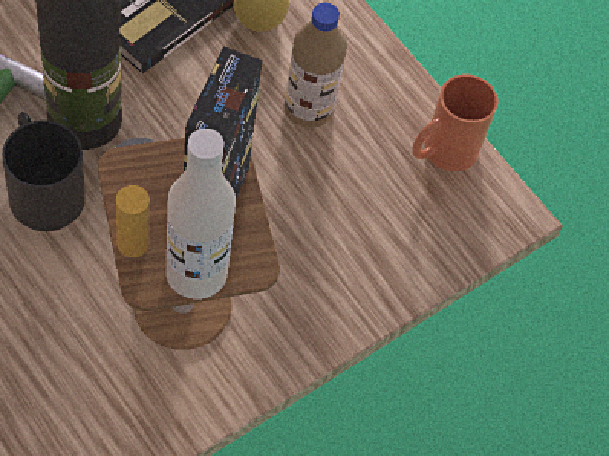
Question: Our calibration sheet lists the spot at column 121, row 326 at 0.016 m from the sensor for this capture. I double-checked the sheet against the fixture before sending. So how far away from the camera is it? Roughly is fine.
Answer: Roughly 1.6 m. The 0.016 m figure must have the wrong number or unit.

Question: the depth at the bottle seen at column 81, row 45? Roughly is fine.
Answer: 1.5 m.

